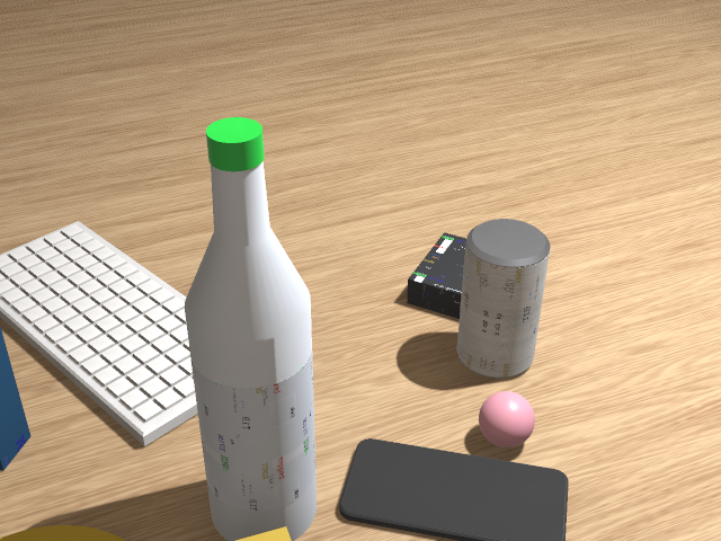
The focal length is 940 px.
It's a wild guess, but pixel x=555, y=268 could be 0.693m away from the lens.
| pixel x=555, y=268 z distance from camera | 0.918m |
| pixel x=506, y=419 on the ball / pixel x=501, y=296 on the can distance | 0.097m |
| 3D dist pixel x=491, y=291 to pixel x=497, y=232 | 0.049m |
